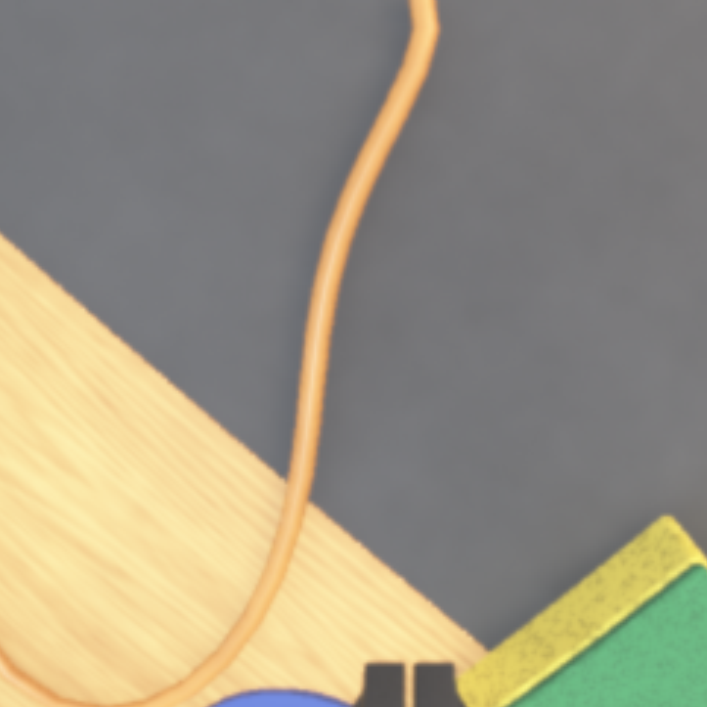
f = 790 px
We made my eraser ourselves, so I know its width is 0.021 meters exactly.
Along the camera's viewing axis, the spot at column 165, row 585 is 0.24 meters out.
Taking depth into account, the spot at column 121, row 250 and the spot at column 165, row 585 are 0.105 meters apart.
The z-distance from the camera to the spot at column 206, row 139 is 0.216 meters.
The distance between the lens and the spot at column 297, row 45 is 0.209 meters.
